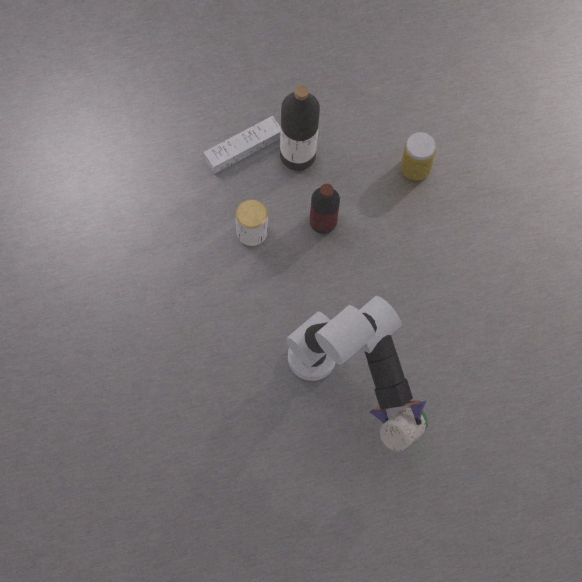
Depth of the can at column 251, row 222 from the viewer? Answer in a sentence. The can at column 251, row 222 has a depth from the camera of 3.1 metres.
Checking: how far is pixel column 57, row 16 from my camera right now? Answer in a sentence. The range from the camera to pixel column 57, row 16 is 3.5 metres.
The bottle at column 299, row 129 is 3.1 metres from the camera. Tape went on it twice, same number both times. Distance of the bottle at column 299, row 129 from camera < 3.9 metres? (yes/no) Yes.
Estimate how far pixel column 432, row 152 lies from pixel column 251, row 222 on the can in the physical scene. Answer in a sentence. The direct distance between pixel column 251, row 222 on the can and pixel column 432, row 152 works out to 0.5 metres.
